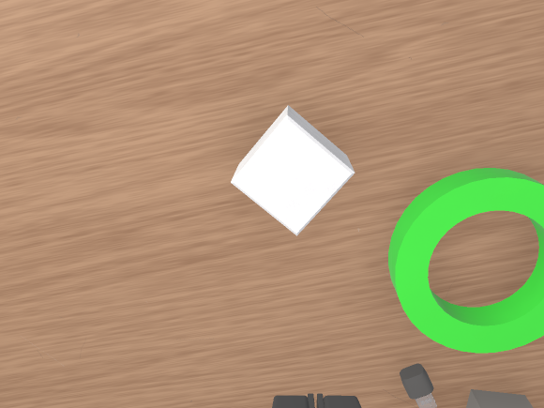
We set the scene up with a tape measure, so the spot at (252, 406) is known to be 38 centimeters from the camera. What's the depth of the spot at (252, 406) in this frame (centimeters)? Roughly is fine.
38 centimeters
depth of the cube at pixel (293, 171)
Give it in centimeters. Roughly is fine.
about 28 centimeters
